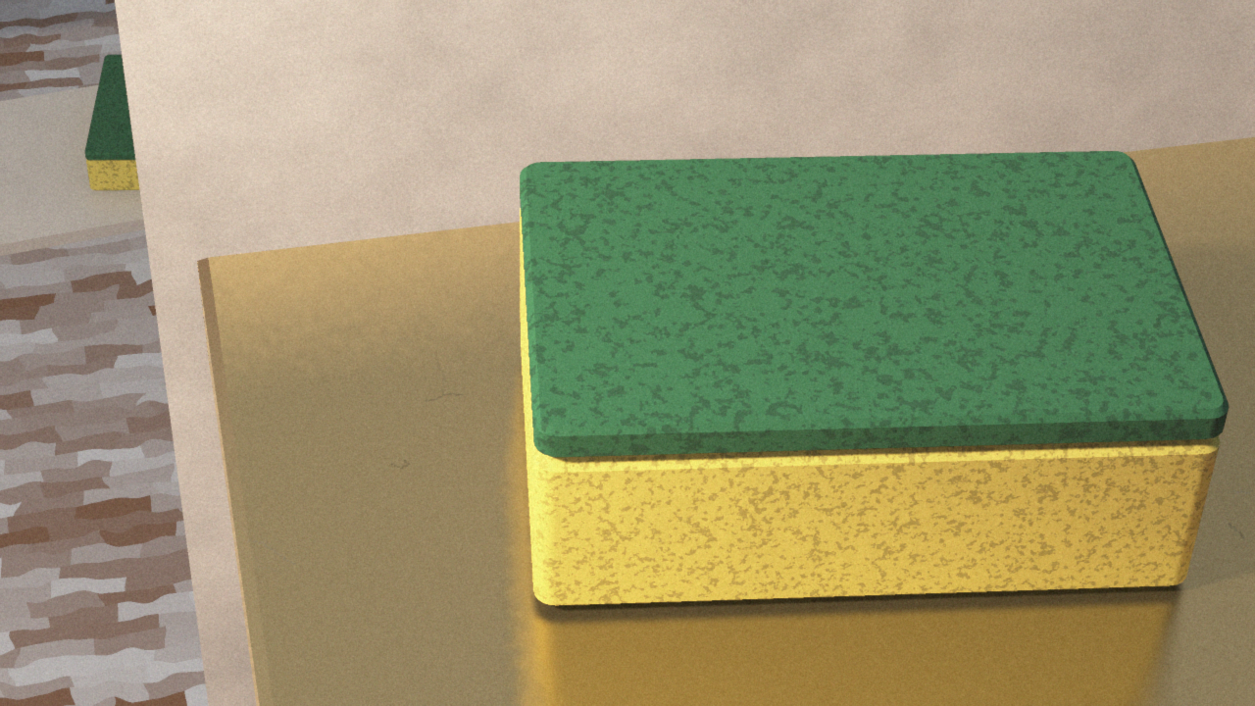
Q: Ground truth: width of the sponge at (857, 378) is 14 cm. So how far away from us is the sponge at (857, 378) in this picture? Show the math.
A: Real size ≈ 14.0 cm (given)
Opposite edges: (523, 384), (1212, 362)
Size in the image = √((1212 − 523)² + (384 − 362)²) = 689 px
Focal length ≈ 2400 px
Distance = focal length × real size / size in the image = 2400 × 14.0 / 689 = 48.8 cm
